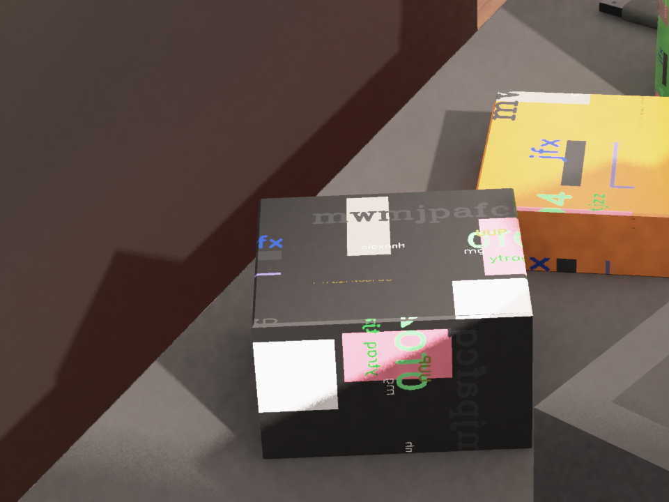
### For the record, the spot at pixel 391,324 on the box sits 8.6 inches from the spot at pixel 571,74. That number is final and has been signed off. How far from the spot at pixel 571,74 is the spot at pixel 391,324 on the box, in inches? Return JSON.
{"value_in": 8.6}

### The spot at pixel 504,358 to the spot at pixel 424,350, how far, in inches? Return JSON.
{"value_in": 0.8}

